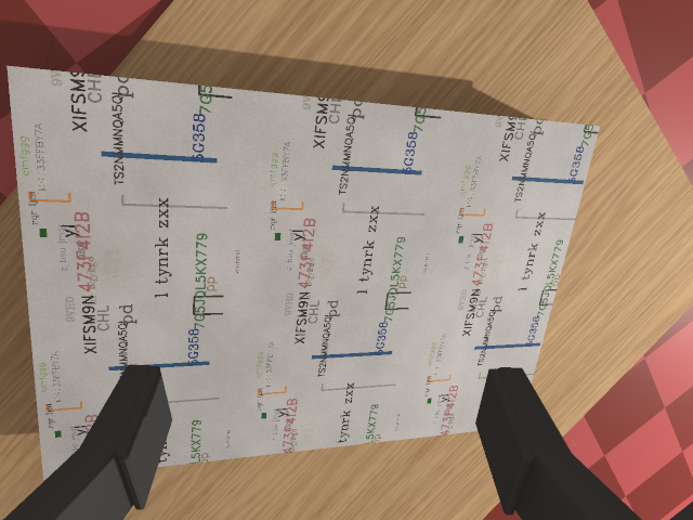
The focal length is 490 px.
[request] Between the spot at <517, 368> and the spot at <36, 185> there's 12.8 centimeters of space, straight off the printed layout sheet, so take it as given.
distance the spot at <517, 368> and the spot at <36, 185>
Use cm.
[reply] 12.8 centimeters
